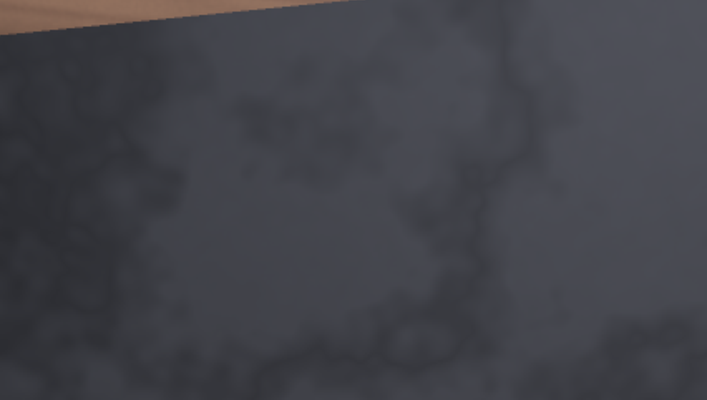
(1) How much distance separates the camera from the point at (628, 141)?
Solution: Approximately 109 mm
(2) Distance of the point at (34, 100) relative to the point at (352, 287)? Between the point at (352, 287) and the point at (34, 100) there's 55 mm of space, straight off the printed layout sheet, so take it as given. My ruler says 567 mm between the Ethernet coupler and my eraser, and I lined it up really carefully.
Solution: 55 mm
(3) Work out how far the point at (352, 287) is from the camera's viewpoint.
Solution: Approximately 111 mm
